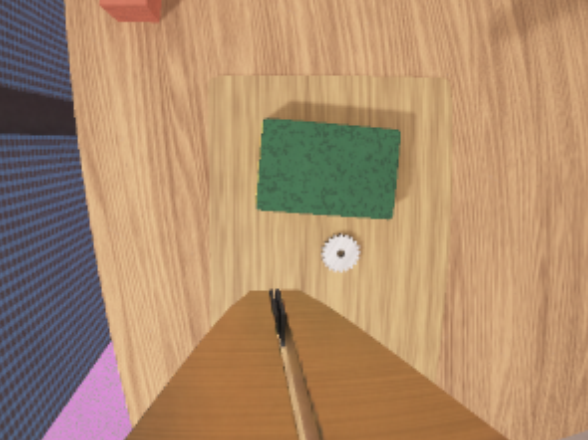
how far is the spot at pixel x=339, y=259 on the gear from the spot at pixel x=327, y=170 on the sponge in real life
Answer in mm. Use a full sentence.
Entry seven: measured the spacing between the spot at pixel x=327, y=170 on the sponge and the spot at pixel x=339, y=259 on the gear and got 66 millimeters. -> The segment joining the spot at pixel x=327, y=170 on the sponge and the spot at pixel x=339, y=259 on the gear has a length of 66 millimeters.
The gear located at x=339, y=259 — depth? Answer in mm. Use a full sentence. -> The distance between the lens and the gear located at x=339, y=259 is 326 millimeters.
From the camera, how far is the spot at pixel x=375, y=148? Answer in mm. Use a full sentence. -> The camera is separated from the spot at pixel x=375, y=148 by 294 millimeters.
